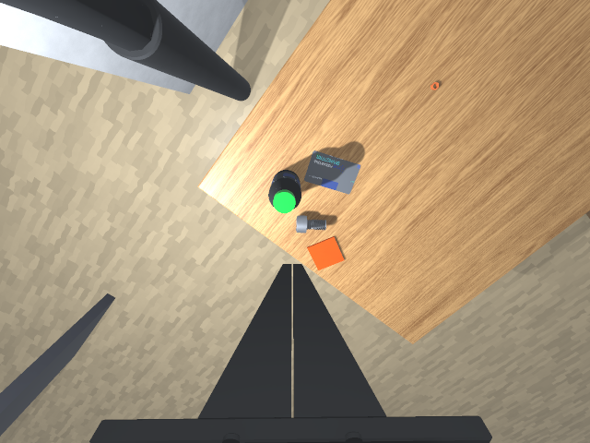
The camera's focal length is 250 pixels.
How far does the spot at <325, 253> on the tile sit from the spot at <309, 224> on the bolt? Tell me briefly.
It's about 7.7 cm.
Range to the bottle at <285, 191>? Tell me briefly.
Maybe 33.8 cm.
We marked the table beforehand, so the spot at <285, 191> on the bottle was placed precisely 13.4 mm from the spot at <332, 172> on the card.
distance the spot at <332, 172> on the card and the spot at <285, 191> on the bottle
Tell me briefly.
About 13.4 cm, going by the photo. Is 13.4 mm a typo?
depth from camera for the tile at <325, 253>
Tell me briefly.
Its depth is about 49.2 cm.
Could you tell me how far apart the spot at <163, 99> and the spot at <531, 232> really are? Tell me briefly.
Straight line: 130.2 cm.
